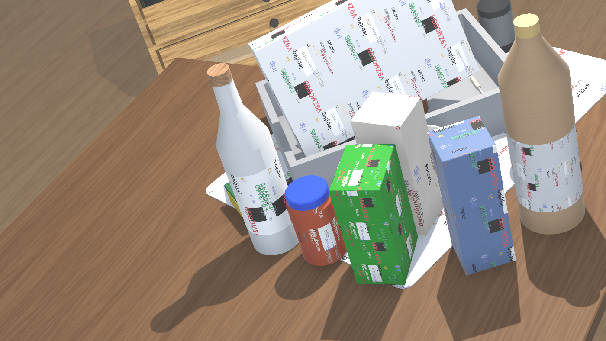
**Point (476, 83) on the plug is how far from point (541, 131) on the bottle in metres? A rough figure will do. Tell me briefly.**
approx 0.4 m

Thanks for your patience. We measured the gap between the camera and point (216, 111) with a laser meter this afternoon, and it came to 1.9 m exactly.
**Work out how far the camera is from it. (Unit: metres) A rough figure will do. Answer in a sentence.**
The depth is 1.9 m.

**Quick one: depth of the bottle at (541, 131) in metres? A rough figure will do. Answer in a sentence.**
The depth is 1.3 m.

